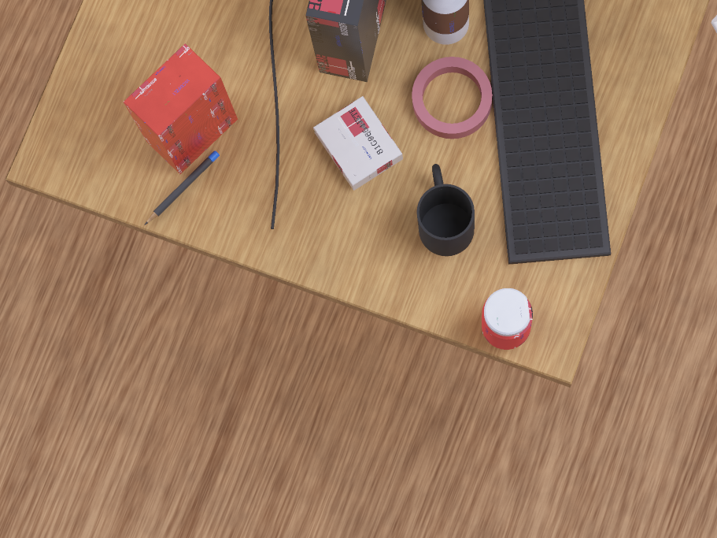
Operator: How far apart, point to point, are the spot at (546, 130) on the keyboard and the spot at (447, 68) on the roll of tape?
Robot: It's about 0.15 m.
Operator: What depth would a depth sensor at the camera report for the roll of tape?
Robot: About 2.44 m.
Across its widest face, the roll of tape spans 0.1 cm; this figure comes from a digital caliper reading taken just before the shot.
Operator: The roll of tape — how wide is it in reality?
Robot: Roughly 0.1 m. The 0.1 cm figure must have the wrong number or unit.
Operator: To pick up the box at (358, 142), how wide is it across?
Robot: 0.08 m wide.
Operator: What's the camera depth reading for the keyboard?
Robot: 2.43 m.
